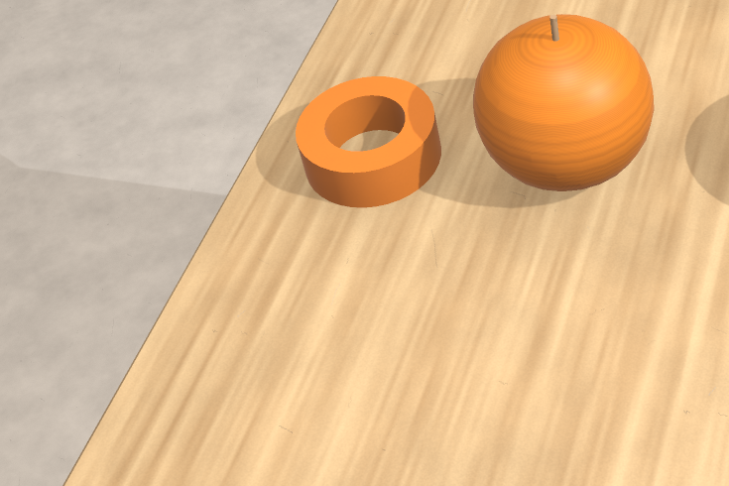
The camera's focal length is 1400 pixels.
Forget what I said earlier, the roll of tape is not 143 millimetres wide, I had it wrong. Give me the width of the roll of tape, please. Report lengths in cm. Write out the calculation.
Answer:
Distance ~ 53.6 cm
Opposite edges: (300, 155), (436, 128)
Size in the image = sqrt((436 - 300)**2 + (155 - 128)**2) = 139 px
Physical size = distance * size in the image / focal length = 53.6 * 139 / 1400 = 5.3 cm
